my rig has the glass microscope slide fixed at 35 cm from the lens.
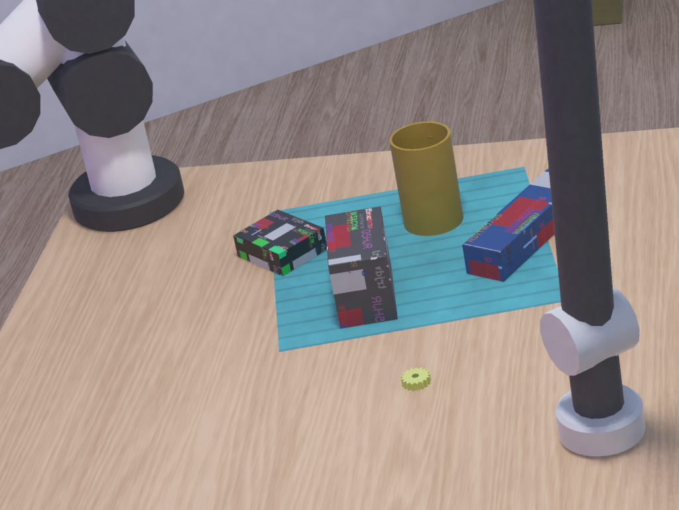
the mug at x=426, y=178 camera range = 225 cm
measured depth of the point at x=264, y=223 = 231 cm
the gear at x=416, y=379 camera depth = 201 cm
